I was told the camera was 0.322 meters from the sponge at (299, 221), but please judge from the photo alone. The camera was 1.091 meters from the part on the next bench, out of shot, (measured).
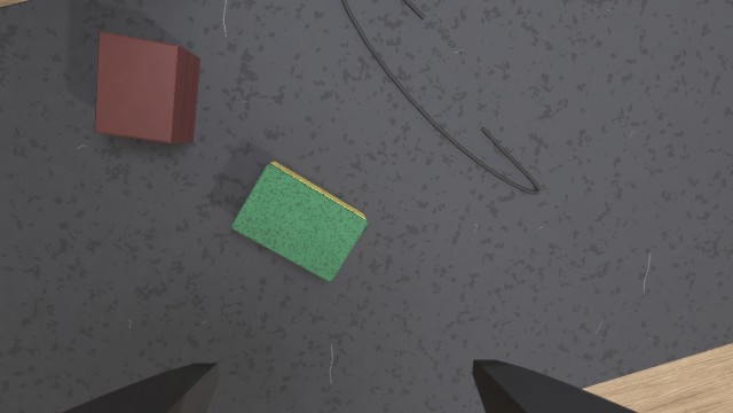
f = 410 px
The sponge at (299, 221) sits 0.356 meters from the camera.
